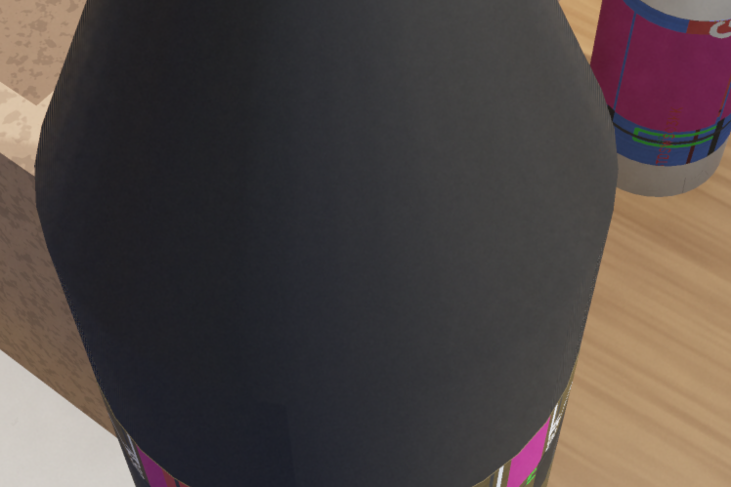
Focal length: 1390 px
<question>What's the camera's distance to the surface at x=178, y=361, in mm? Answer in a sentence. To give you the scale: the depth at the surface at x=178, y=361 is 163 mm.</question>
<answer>Along the camera's viewing axis, the surface at x=178, y=361 is 163 mm out.</answer>
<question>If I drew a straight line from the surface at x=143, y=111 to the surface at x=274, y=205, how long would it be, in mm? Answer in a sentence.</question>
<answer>Measured point to point, the surface at x=143, y=111 and the surface at x=274, y=205 are 17 mm apart.</answer>
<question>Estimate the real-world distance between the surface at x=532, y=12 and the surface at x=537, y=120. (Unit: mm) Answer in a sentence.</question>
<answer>A string stretched from the surface at x=532, y=12 to the surface at x=537, y=120 would measure 12 mm.</answer>
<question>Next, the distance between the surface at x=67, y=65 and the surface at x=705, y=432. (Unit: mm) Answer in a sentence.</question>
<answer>The 3D distance between the surface at x=67, y=65 and the surface at x=705, y=432 comes to 243 mm.</answer>
